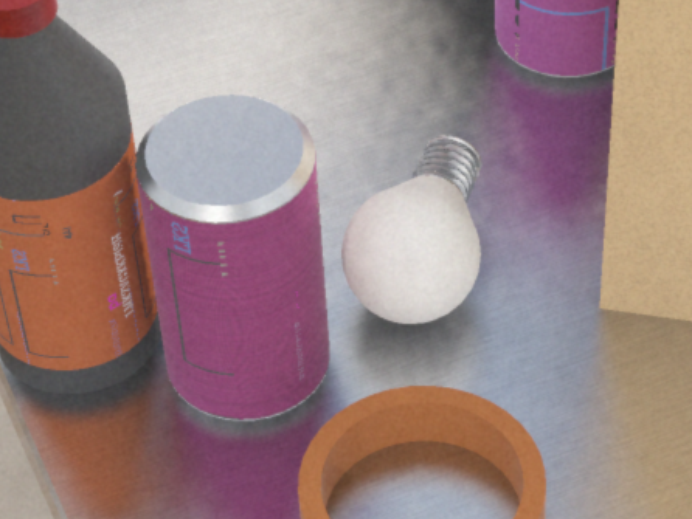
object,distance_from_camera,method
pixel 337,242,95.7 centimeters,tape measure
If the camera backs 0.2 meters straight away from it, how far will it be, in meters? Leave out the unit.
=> 1.157
